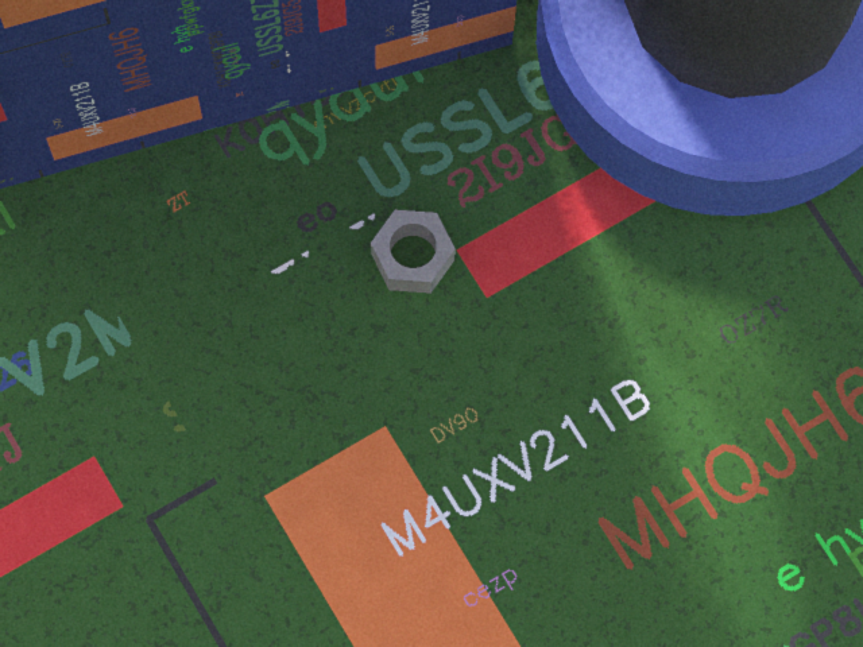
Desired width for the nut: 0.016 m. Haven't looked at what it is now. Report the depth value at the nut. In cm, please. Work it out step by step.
Physical size ≈ 2.2 cm
Endpoints: (371, 248), (453, 254)
Size in pixels = sqrt((453 - 371)^2 + (254 - 248)^2) = 82 px
Focal length ≈ 2550 px
Depth = focal length * physical size / size in pixels = 2550 * 2.2 / 82 = 68.4 cm
